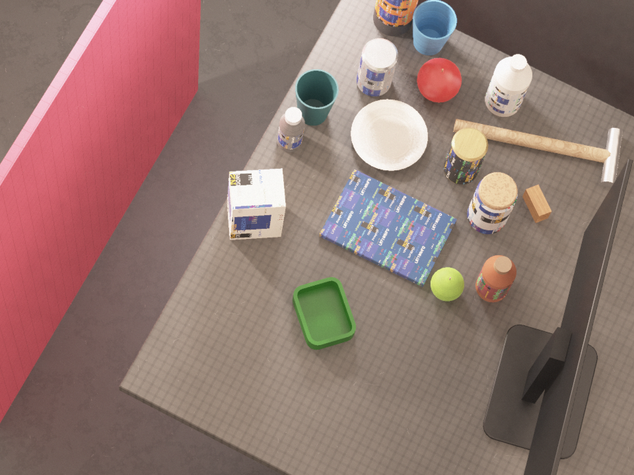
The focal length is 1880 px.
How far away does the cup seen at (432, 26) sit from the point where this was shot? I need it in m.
3.58 metres or so.
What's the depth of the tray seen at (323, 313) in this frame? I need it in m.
The camera is 3.38 metres from the tray seen at (323, 313).
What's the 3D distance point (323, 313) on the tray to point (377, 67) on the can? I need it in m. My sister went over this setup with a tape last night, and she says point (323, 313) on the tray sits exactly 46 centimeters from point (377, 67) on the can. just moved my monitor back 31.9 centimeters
0.46 metres, going by the figure you gave.
